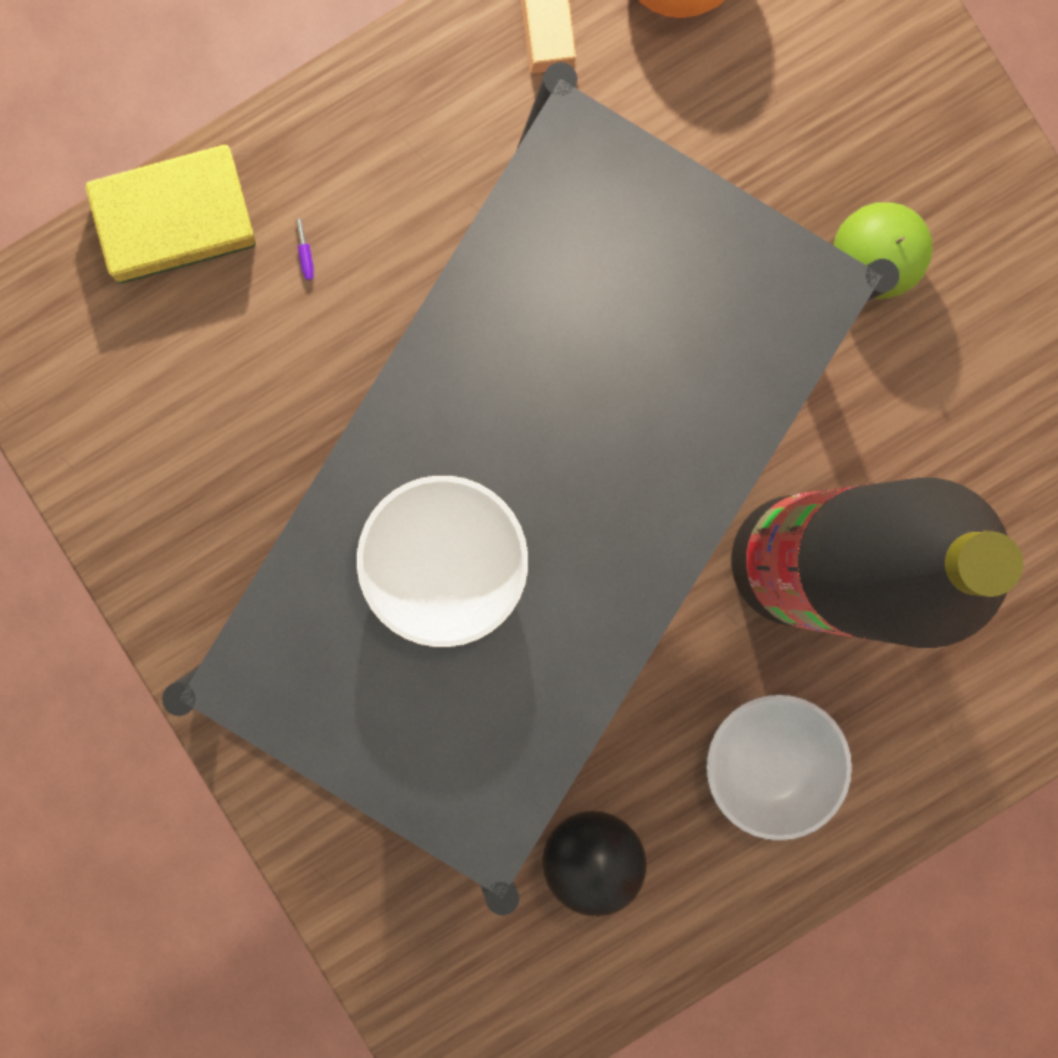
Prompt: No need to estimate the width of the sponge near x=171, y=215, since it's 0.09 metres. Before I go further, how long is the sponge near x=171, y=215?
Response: 0.13 metres

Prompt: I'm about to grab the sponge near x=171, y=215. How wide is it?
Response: 0.09 metres

